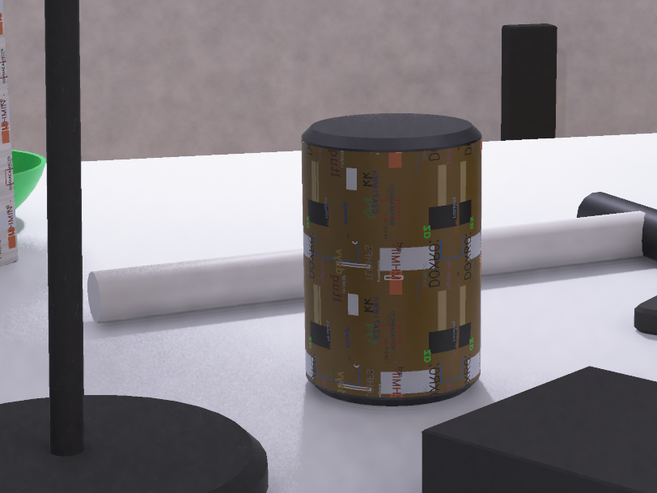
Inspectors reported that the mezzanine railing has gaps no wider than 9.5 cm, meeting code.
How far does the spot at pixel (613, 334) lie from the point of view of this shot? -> 76.9 cm
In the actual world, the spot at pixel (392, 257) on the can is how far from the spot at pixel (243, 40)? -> 339.6 cm
